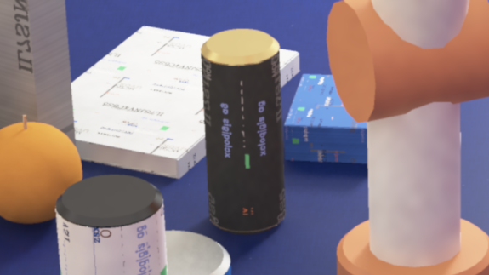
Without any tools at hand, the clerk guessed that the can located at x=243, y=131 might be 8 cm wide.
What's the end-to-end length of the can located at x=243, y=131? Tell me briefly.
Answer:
The longest visible dimension of the can located at x=243, y=131 is 14 cm.
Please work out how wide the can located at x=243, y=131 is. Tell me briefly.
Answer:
In reality, the can located at x=243, y=131 is 5 cm wide.
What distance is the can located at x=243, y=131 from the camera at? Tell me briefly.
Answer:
Relative to the camera, the can located at x=243, y=131 sits at a depth of 191 cm.
